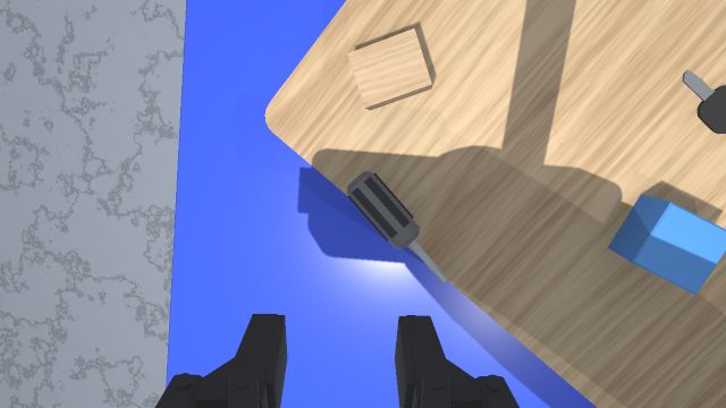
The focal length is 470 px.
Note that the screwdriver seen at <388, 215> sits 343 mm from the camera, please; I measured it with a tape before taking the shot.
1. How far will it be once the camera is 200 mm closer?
143 mm
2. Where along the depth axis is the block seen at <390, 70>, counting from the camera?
approximately 325 mm
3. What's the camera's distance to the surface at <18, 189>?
approximately 1637 mm
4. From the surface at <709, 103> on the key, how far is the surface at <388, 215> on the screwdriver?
approximately 234 mm
